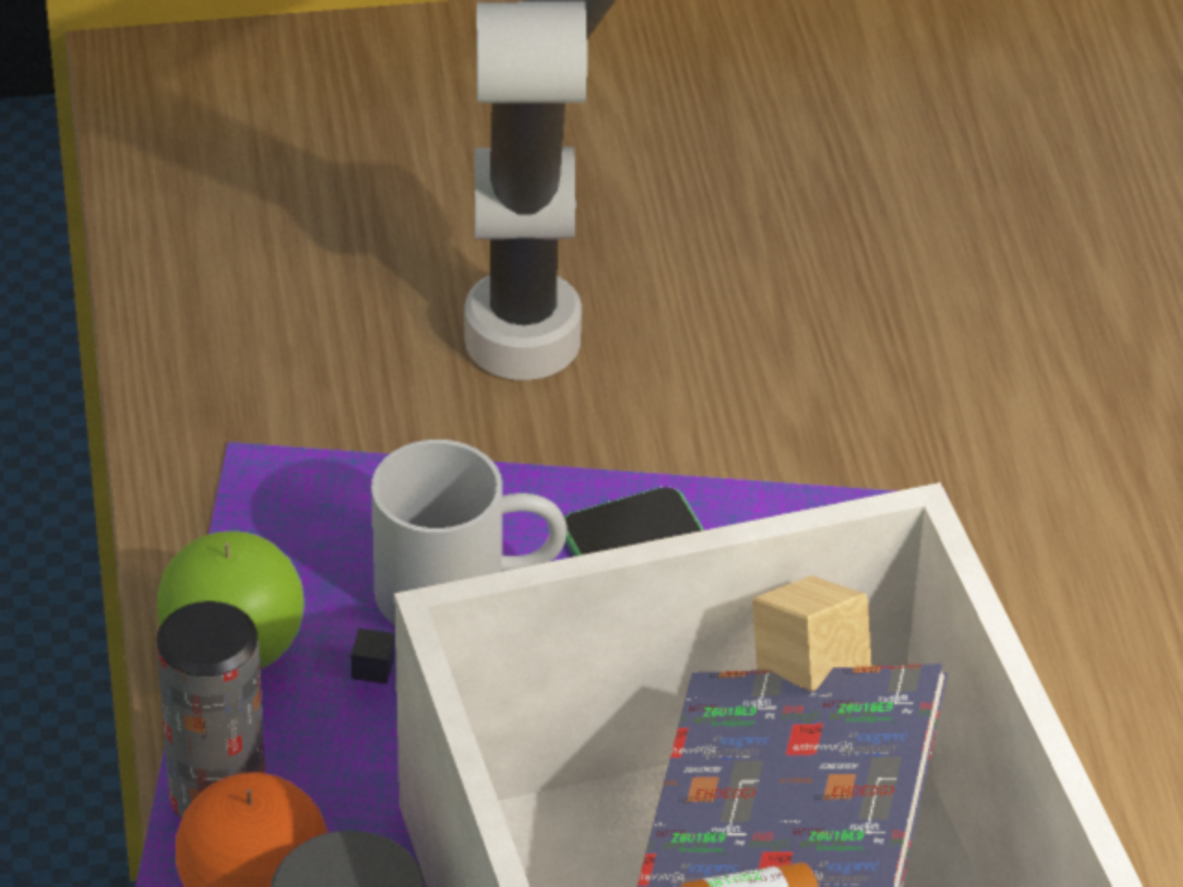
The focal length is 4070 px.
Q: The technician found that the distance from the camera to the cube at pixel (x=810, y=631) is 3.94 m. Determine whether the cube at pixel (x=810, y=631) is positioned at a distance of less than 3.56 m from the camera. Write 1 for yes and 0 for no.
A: 0
